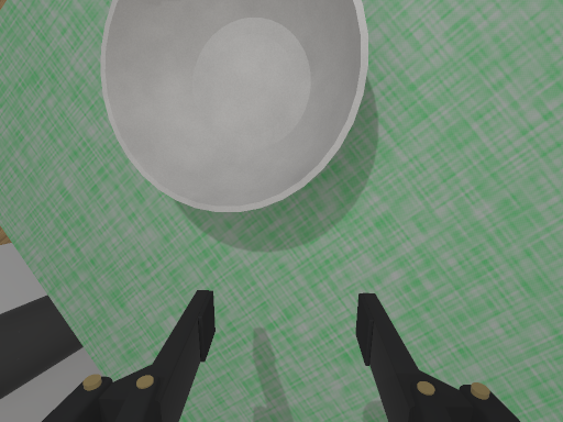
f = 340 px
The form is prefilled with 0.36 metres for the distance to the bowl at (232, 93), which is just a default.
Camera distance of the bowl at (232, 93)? About 0.194 metres.
